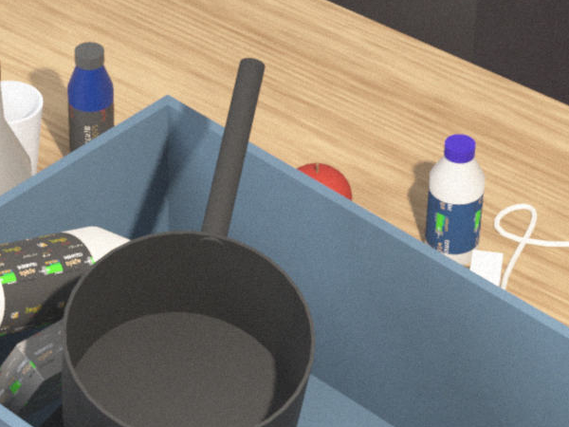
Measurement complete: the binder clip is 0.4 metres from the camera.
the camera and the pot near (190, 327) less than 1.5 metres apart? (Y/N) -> N
